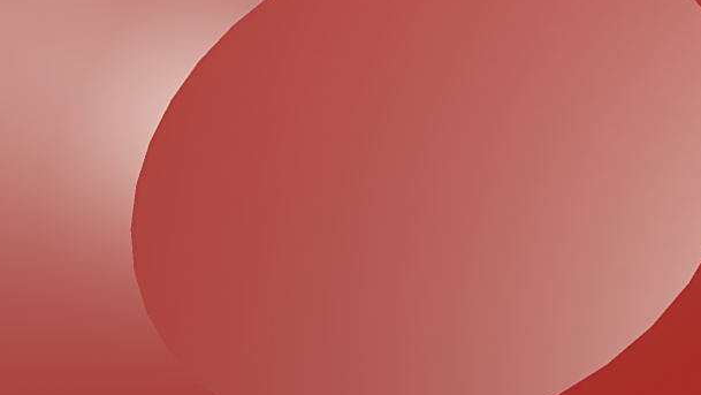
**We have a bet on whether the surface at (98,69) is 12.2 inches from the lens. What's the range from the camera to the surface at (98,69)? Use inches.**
The surface at (98,69) is at a depth of 14.8 inches.

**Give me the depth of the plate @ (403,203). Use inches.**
The range from the camera to the plate @ (403,203) is 13.8 inches.

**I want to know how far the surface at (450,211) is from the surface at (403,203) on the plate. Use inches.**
The segment joining the surface at (403,203) on the plate and the surface at (450,211) has a length of 0.3 inches.

